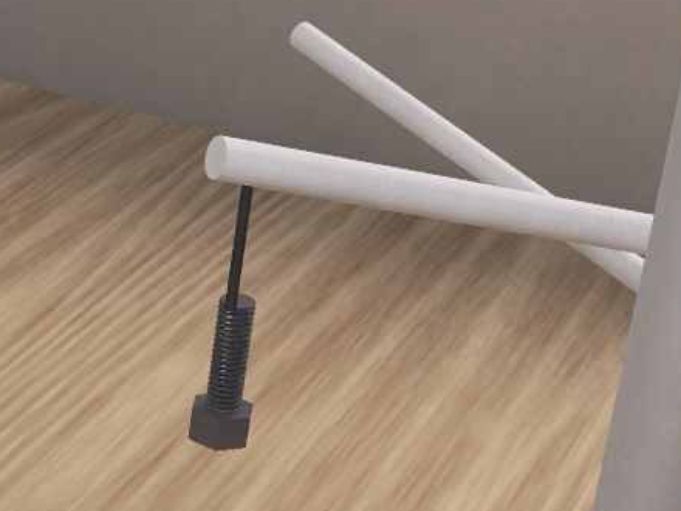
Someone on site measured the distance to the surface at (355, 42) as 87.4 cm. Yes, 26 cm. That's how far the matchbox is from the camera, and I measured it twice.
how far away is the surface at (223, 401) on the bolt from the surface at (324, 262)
Roughly 39.7 cm

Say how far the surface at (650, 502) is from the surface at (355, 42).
Roughly 62.9 cm

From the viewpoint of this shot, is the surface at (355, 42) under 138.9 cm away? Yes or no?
Yes

